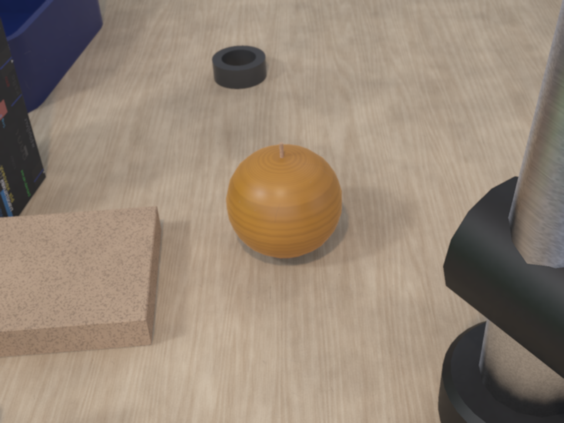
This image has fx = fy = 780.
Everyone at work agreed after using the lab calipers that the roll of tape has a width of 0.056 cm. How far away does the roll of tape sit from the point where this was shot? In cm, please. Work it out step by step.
0.056 cm can't be right, so I'll go by the picture.
Physical size ~ 4.8 cm
Edge pixels: (213, 68), (266, 65)
Apparent size = sqrt((266 - 213)**2 + (68 - 65)**2) = 53 px
Distance = focal length * physical size / apparent size = 780 * 4.8 / 53 = 70.6 cm
